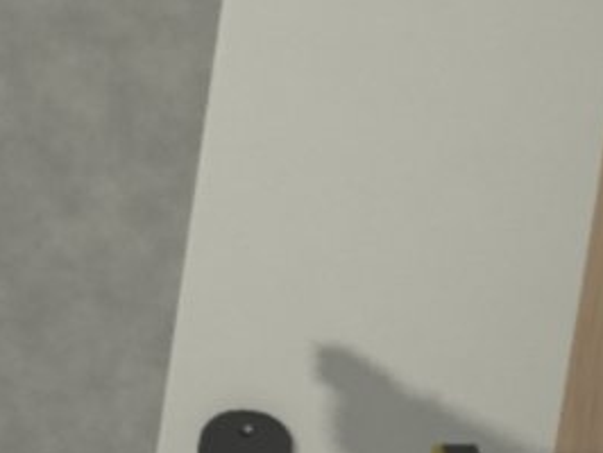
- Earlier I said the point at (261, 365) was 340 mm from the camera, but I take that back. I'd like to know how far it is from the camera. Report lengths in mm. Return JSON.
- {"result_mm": 247}
